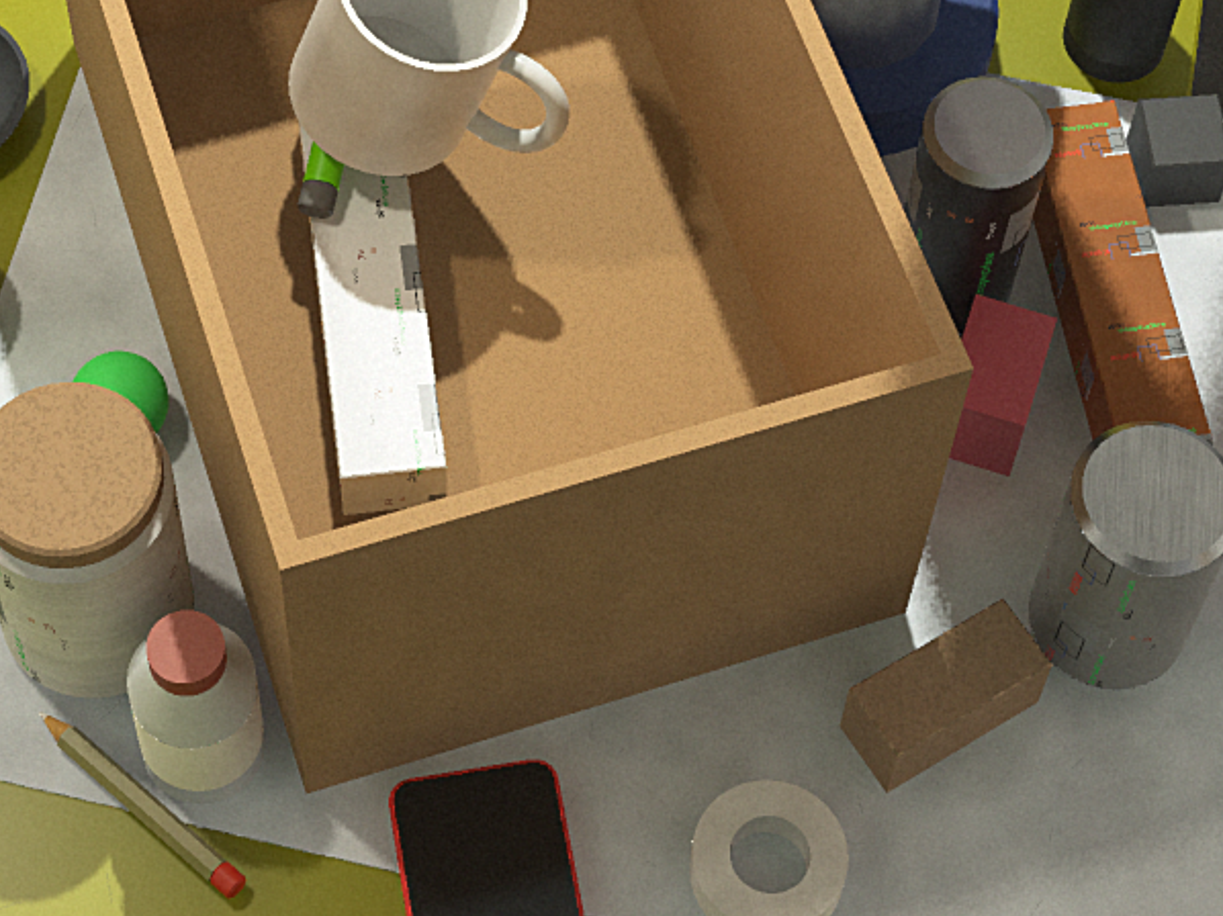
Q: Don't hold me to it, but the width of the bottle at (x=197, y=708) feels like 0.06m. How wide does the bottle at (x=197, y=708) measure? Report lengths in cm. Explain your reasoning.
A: Distance ≈ 131.1 cm
Opposite edges: (133, 719), (258, 694)
Size in pixels = √((258 - 133)² + (719 - 694)²) = 127 px
Focal length ≈ 3400 px
Real size = distance · size in pixels / focal length = 131.1 · 127 / 3400 = 4.9 cm
